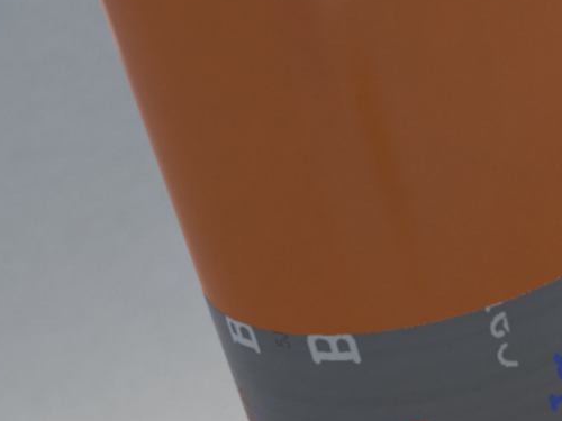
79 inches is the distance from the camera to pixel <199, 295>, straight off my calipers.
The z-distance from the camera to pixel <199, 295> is 79 inches.
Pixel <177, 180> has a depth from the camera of 13.4 inches.
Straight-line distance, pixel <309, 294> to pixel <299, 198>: 0.9 inches.
